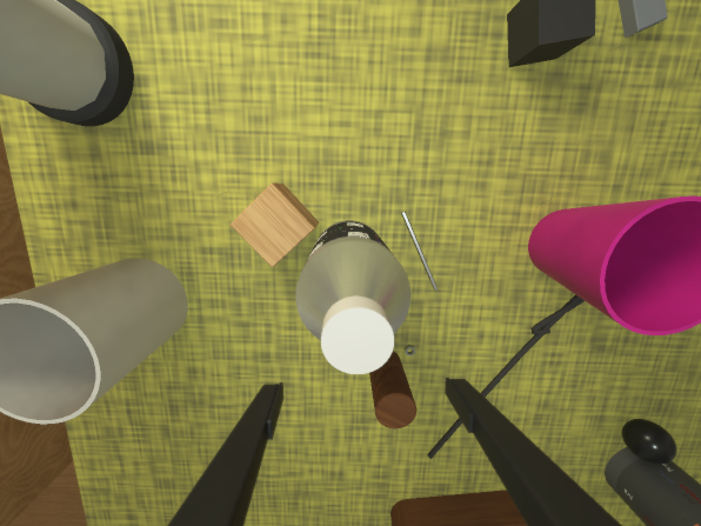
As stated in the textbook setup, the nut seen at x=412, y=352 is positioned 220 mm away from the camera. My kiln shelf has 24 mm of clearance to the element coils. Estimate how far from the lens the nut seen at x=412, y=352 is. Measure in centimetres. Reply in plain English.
That's given as 22cm.
